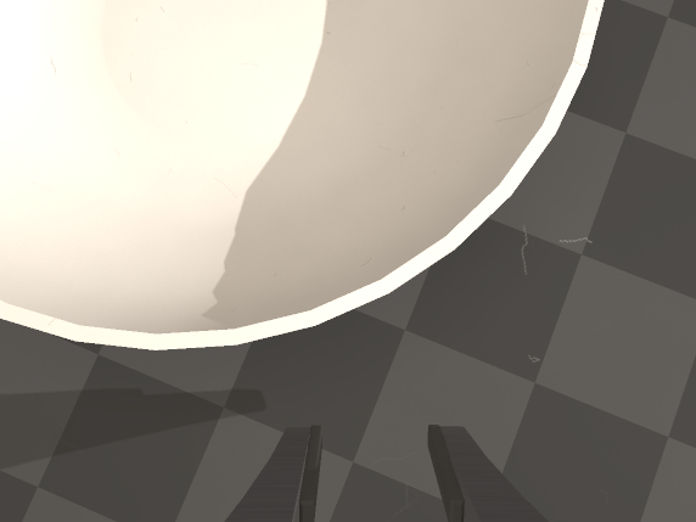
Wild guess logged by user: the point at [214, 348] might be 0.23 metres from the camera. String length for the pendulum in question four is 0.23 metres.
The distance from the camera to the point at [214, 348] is 0.149 metres.
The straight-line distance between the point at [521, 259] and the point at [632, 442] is 0.054 metres.
